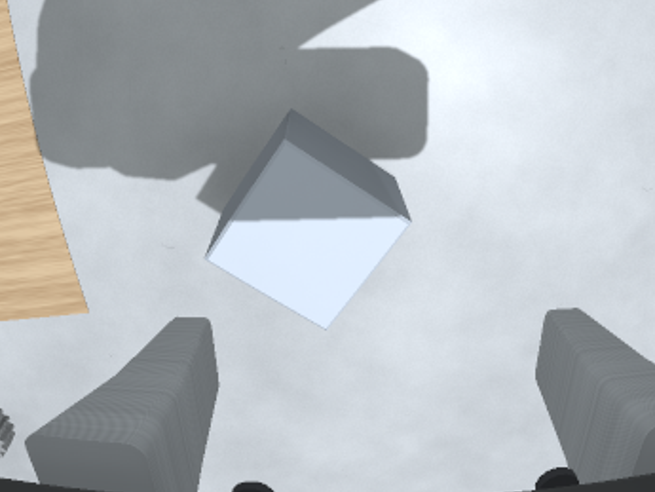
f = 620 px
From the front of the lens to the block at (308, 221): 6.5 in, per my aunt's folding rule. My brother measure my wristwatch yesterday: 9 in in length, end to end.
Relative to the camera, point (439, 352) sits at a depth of 9.1 in.
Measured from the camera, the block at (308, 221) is 6.5 in away.
